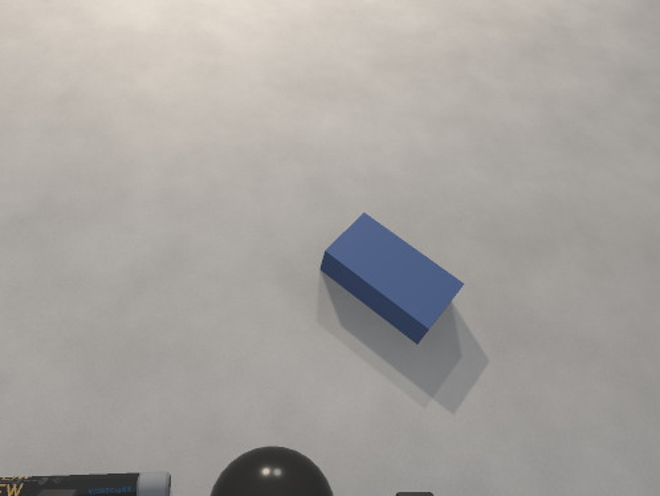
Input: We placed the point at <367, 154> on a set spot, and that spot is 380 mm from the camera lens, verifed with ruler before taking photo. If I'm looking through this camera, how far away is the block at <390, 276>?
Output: The camera is 301 mm from the block at <390, 276>.
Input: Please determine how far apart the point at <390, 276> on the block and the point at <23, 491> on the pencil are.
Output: 205 mm
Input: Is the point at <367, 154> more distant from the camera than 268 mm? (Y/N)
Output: Y
